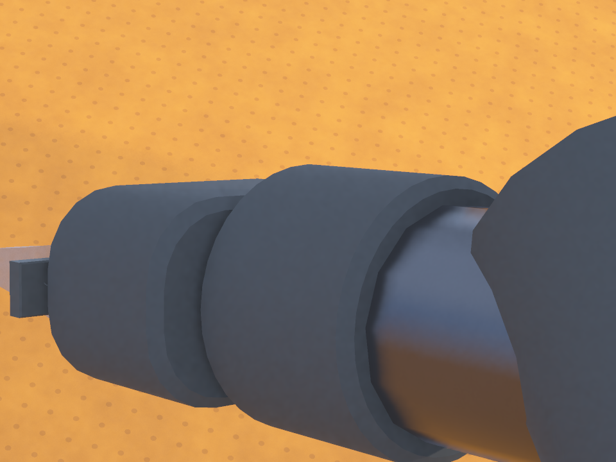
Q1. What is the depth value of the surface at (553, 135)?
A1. ~1.989 m.

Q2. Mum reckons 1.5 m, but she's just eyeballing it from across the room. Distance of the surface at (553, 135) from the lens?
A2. ~1.989 m.

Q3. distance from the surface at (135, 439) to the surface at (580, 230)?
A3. ~1.289 m.

